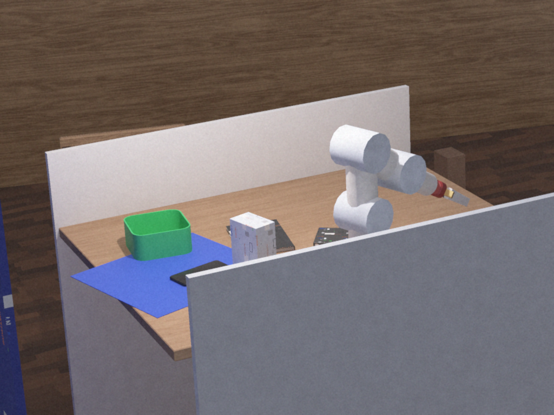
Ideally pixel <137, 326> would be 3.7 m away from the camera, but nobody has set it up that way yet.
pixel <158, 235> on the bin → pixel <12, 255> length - 2.6 m
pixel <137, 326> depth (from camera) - 4.5 m
